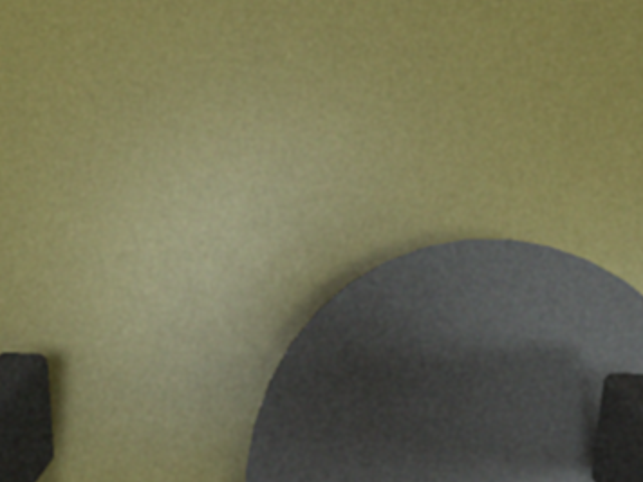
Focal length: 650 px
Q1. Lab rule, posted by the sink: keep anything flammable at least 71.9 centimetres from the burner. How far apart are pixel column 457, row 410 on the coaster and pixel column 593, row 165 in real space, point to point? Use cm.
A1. 5.5 centimetres

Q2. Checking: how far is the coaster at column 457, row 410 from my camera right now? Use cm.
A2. 11.8 centimetres

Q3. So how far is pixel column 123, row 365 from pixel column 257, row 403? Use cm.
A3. 2.5 centimetres

